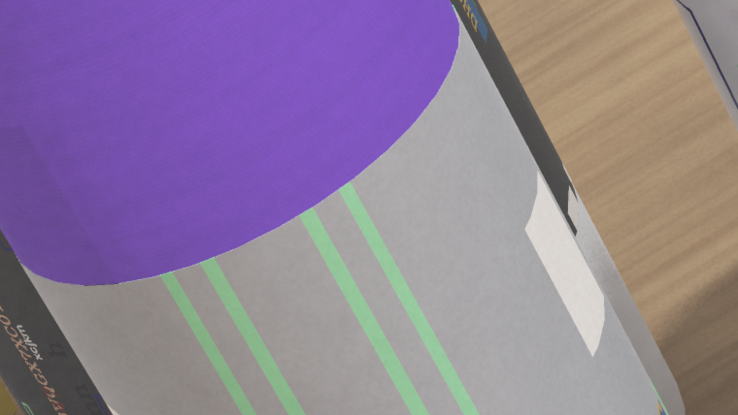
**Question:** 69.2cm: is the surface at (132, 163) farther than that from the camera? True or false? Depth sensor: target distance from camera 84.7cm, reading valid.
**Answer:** True.

